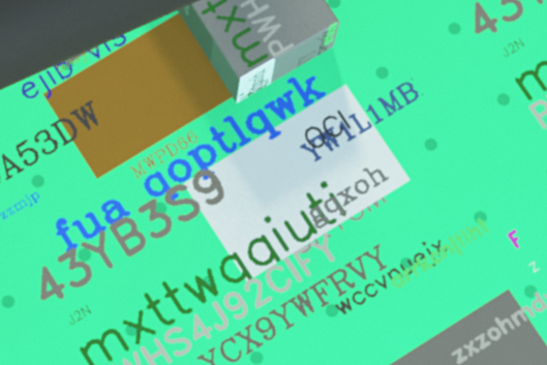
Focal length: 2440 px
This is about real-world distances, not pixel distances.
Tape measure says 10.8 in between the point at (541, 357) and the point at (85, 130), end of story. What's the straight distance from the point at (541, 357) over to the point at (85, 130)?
Straight-line distance, the point at (541, 357) to the point at (85, 130): 10.8 in.
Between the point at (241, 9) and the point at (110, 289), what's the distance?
Going straight from the point at (241, 9) to the point at (110, 289) covers 6.5 in.
